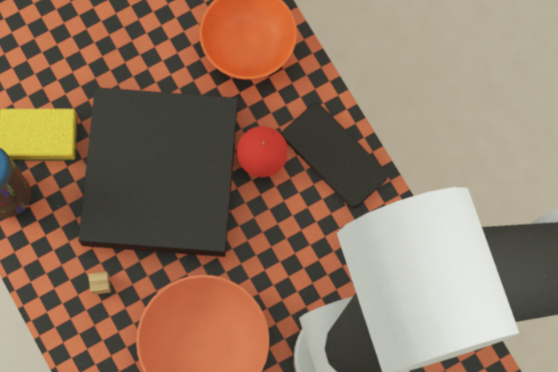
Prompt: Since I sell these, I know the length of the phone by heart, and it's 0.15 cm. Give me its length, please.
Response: It looks closer to 0.15 meters, so I'd double-check that 0.15 cm.

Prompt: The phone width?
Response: 0.07 meters.

